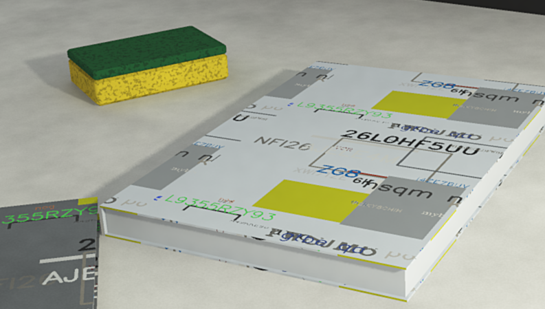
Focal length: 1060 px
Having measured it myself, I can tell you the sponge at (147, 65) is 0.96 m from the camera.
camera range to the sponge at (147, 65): 0.96 m
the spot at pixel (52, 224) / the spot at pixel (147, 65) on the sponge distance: 0.29 m
